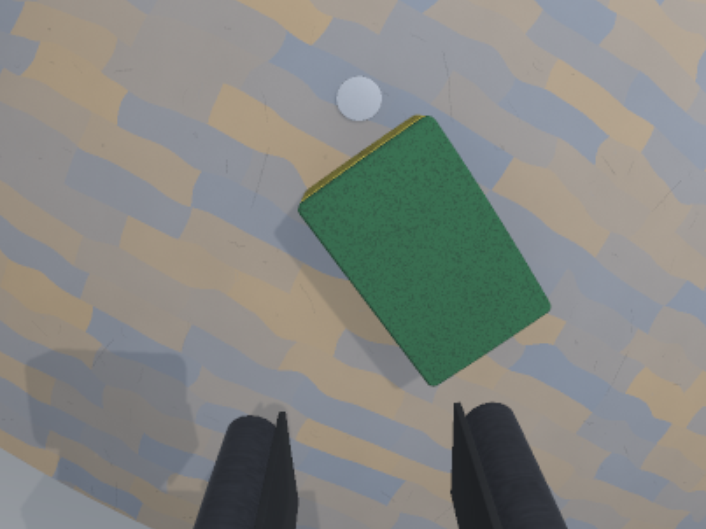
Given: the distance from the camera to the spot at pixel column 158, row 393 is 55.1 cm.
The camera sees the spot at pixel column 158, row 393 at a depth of 55.1 cm.
